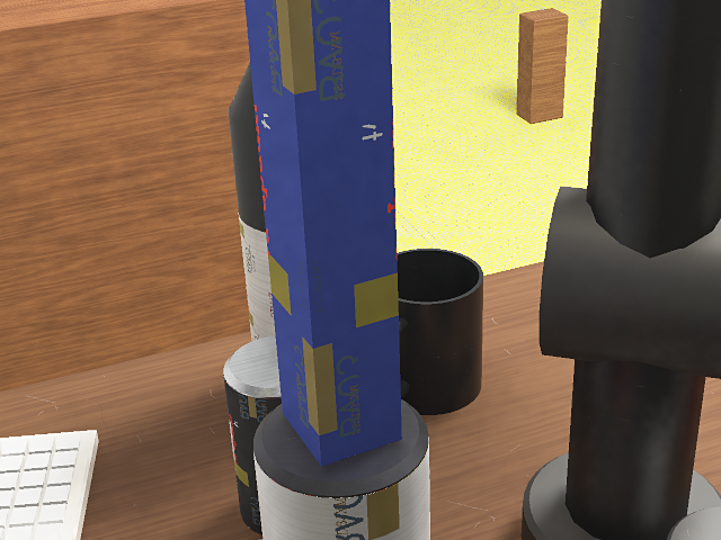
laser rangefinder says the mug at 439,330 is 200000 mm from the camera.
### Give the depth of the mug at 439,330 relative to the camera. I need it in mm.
200000 mm can't be right. It looks like about 802 mm.

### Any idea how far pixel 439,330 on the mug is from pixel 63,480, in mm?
284 mm.

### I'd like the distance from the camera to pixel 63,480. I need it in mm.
762 mm.

